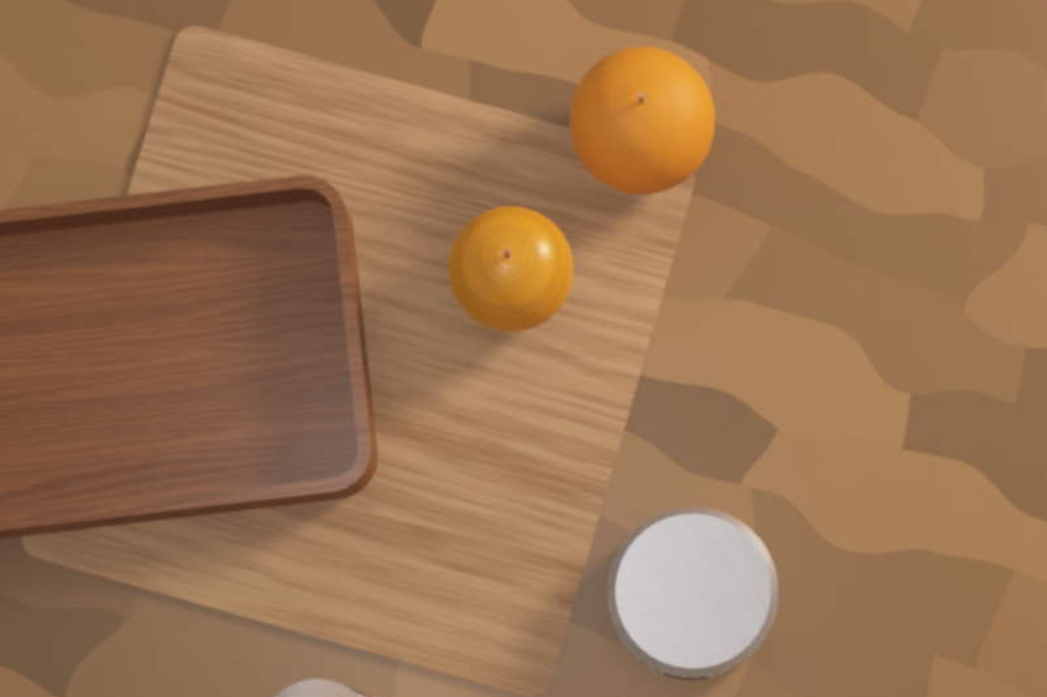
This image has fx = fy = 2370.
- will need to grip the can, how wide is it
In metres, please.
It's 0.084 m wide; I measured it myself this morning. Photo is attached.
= 0.084
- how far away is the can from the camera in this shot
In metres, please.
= 1.172
